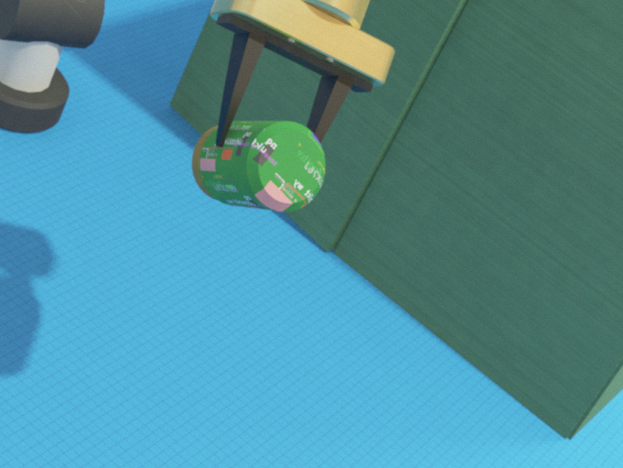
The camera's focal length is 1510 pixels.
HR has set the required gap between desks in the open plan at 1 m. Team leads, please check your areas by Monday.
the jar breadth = 0.06 m
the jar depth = 1.01 m
